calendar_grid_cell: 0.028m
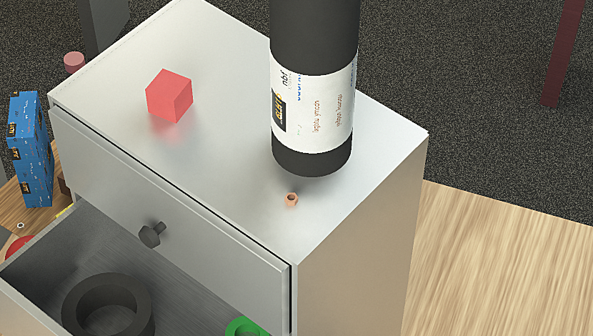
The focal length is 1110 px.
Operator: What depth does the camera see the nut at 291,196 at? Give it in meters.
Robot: Roughly 1.177 m.
